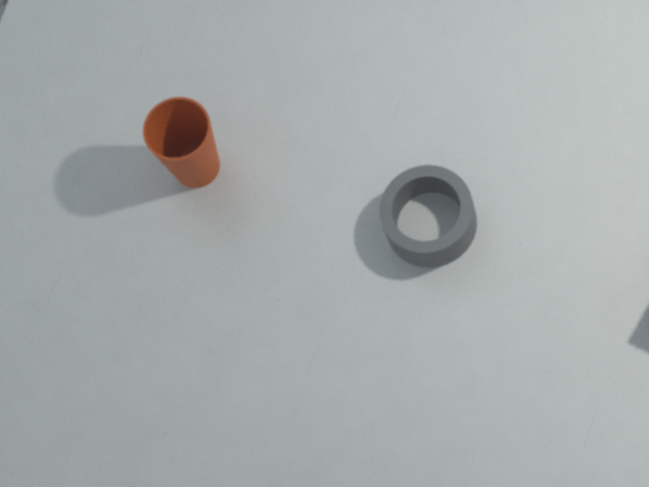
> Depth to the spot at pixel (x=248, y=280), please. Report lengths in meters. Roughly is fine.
2.6 m.
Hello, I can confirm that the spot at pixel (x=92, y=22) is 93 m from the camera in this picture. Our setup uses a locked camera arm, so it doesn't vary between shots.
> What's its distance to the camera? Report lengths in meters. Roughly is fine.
About 2.8 m, going by the photo. Is 93 m a typo?
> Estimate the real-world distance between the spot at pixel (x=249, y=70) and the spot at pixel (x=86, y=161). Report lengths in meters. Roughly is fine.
0.2 m.
